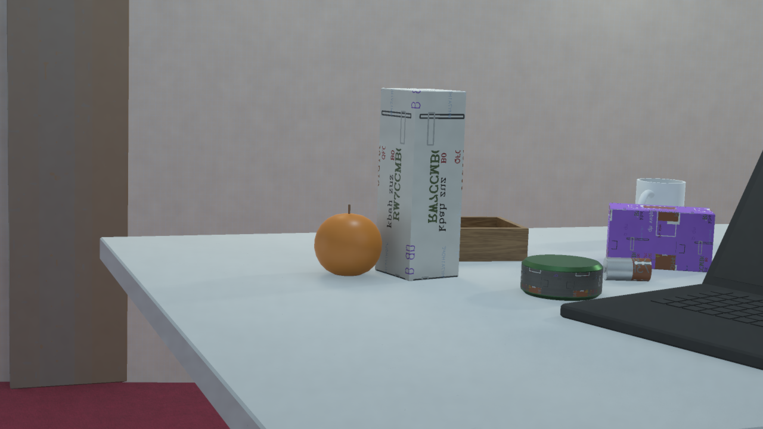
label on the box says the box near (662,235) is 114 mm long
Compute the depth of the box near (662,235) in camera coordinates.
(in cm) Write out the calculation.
Physical span ≈ 11.4 cm (given)
Edge pixels: (607, 234), (713, 240)
Span in the image = √((713 - 607)² + (240 - 234)²) = 106 px
Focal length ≈ 1170 px
Depth = focal length · physical span / span in the image = 1170 · 11.4 / 106 = 125.8 cm
